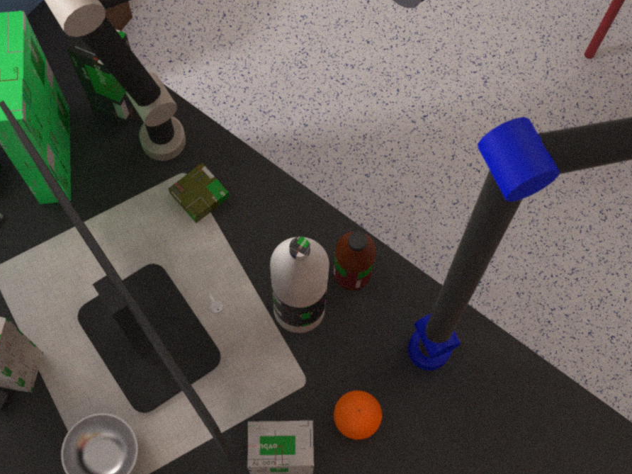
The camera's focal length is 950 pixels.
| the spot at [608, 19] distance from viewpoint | 2.5 meters |
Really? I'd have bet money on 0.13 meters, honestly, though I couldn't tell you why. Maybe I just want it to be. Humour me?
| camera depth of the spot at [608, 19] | 2.5 meters |
